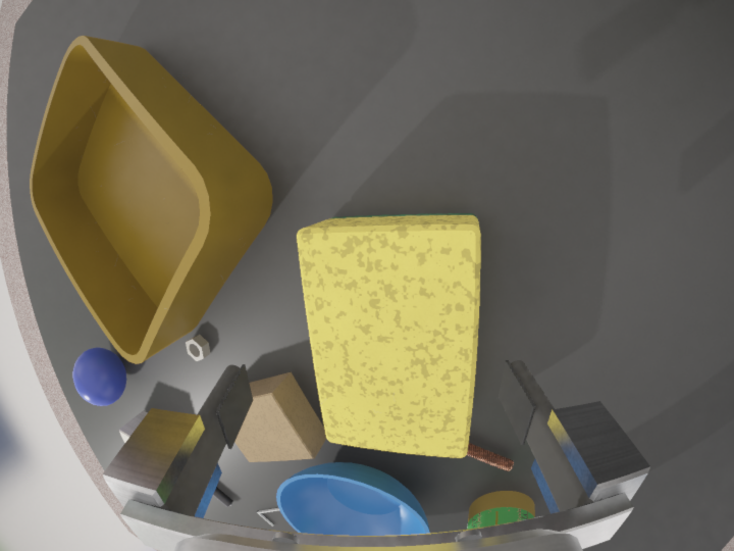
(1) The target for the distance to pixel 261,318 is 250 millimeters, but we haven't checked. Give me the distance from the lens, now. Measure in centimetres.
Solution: 20.9 centimeters
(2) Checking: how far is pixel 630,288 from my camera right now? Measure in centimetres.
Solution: 14.2 centimeters
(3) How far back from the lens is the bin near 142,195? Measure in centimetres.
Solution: 20.9 centimeters
